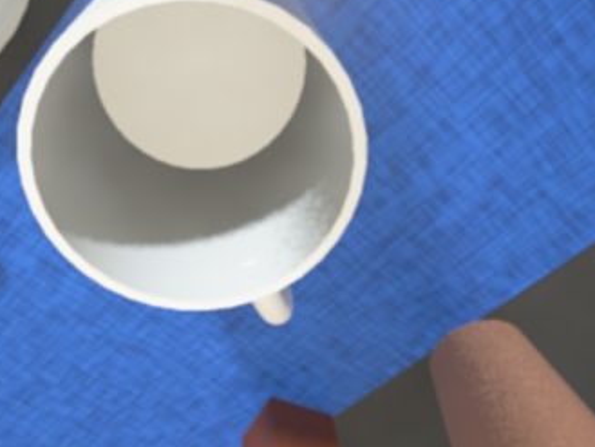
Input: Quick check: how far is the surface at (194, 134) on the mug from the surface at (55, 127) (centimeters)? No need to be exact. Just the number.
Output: 8
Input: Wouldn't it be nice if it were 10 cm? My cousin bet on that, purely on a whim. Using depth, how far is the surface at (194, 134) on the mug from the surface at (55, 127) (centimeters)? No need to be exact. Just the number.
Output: 8
